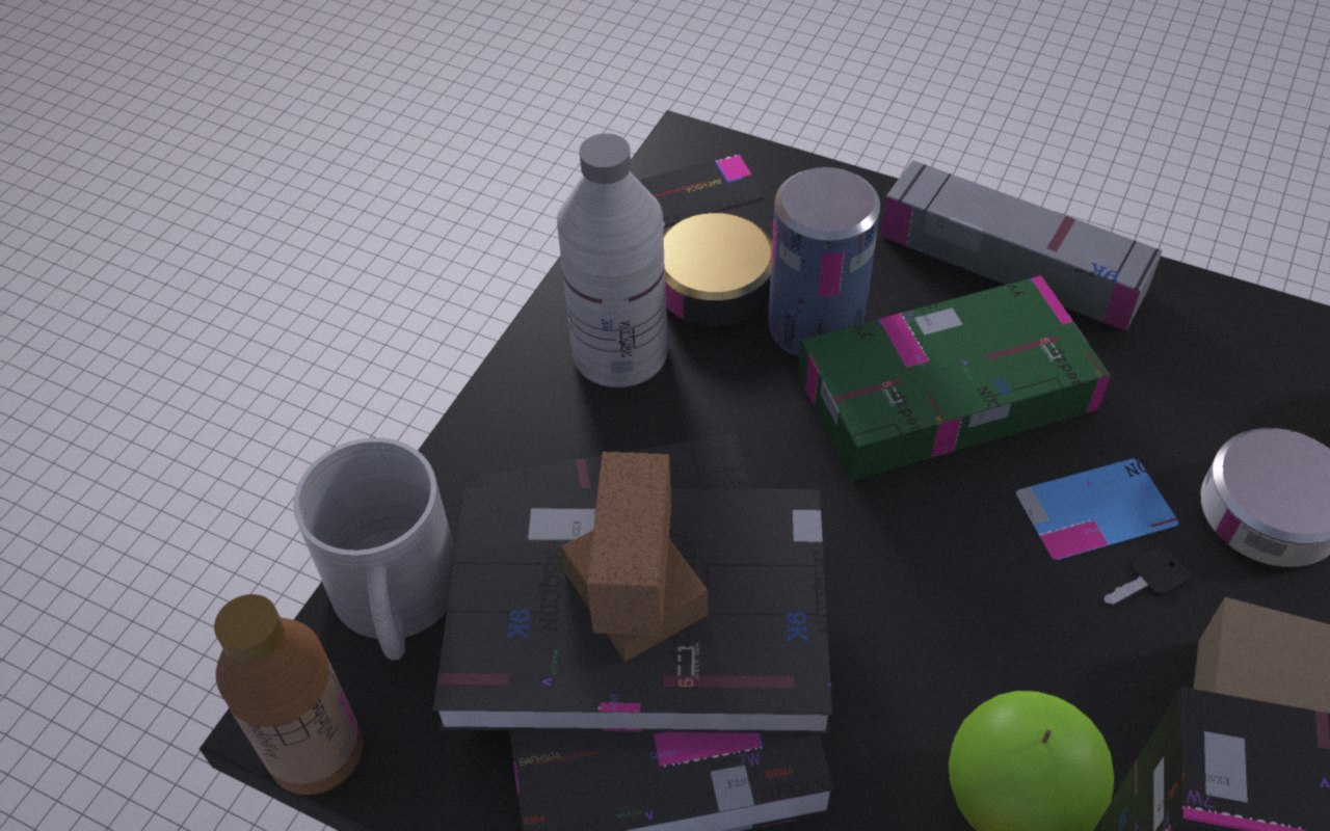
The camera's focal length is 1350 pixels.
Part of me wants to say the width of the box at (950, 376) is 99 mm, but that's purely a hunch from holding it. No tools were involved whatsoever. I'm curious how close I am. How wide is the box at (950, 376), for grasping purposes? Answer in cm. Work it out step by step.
Distance from the camera ~ 88.3 cm
Edge pixels: (933, 304), (974, 444)
Span in pixels = sqrt((974 - 933)**2 + (444 - 304)**2) = 146 px
Real span = distance from the camera * span in pixels / focal length = 88.3 * 146 / 1350 = 9.5 cm
